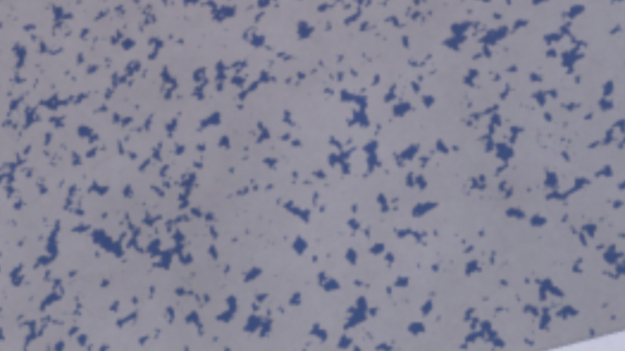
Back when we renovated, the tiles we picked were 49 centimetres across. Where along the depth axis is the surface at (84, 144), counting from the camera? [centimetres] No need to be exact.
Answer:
32 centimetres.
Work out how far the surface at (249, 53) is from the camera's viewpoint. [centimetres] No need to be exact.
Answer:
31 centimetres.
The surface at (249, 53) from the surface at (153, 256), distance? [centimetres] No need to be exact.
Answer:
6 centimetres.
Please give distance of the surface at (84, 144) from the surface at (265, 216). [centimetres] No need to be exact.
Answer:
7 centimetres.
